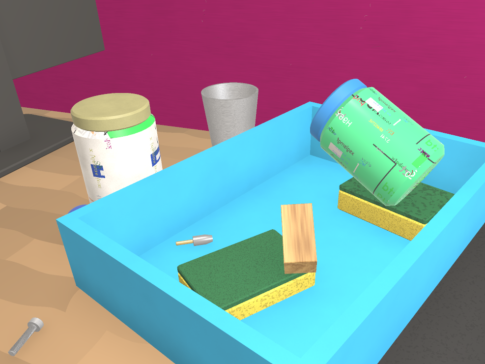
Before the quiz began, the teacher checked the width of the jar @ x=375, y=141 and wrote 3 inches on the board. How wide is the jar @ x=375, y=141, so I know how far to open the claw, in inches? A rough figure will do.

3 inches.

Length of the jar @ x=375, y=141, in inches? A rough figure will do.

5 inches.

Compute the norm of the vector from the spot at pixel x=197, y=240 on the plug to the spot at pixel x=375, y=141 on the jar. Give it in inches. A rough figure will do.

8 inches.

